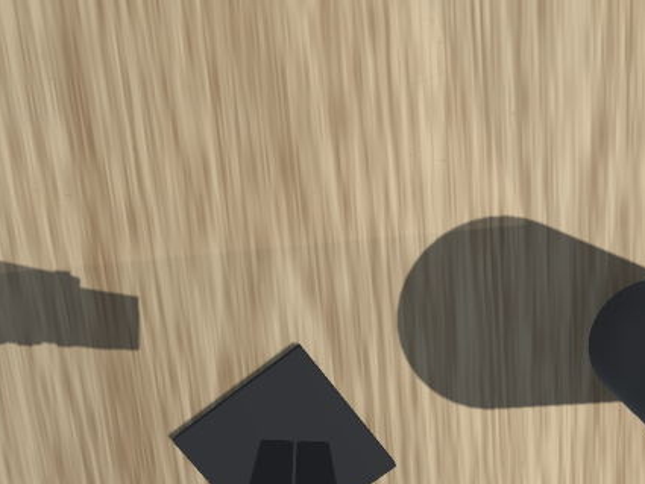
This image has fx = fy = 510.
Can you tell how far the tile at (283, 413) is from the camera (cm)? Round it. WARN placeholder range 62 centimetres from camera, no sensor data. approximately 21 centimetres
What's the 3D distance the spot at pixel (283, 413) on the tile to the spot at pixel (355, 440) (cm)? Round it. approximately 3 centimetres
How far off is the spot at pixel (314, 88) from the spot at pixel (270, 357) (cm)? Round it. approximately 11 centimetres
